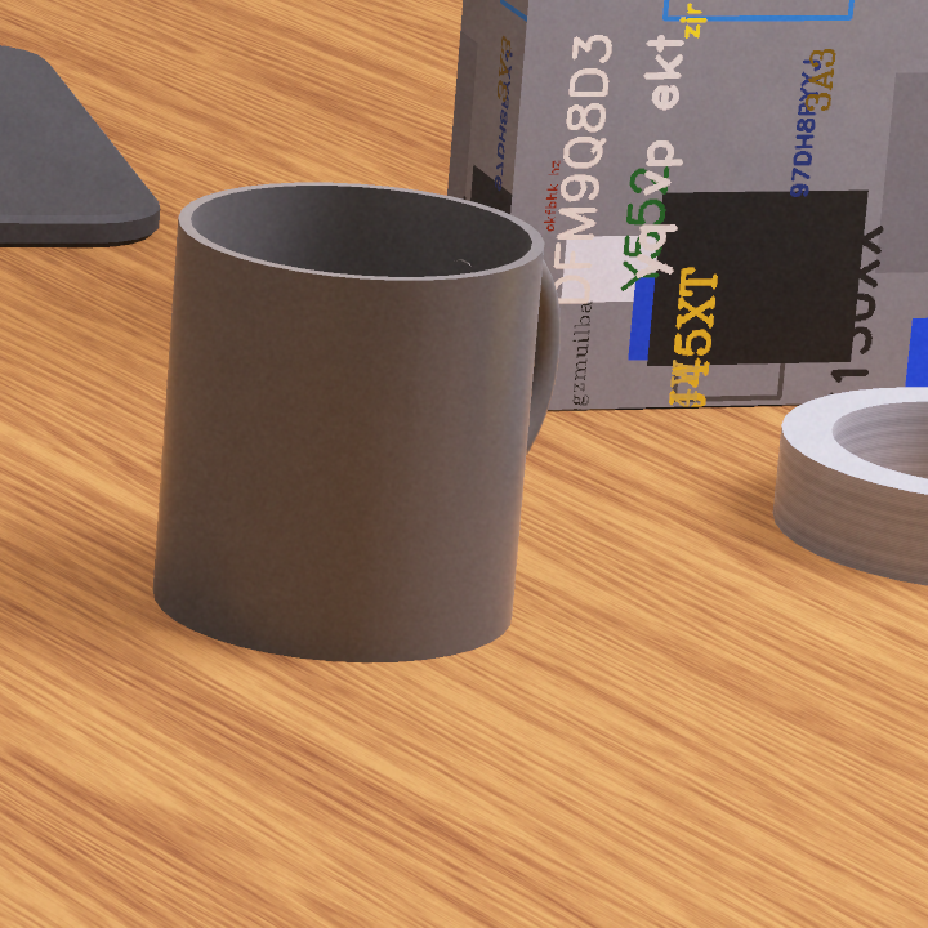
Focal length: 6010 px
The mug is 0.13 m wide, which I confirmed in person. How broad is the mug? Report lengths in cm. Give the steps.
True size ≈ 13.0 cm (your figure)
No estimate is needed, so the answer is 13.0 cm.
